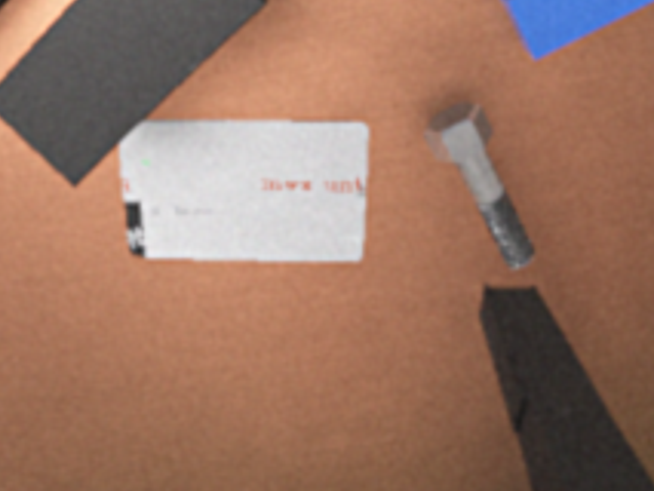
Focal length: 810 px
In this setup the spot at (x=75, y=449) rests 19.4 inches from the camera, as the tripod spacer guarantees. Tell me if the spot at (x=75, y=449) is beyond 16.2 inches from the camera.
yes

